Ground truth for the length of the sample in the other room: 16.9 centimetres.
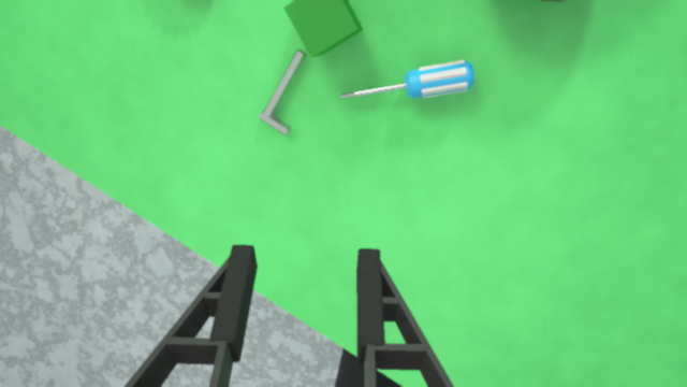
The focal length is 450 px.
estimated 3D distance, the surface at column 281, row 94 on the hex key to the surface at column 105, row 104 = 14.6 centimetres
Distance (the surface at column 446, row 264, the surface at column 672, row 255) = 16.2 centimetres
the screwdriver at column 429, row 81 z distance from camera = 29.7 centimetres
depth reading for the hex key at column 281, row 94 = 32.6 centimetres
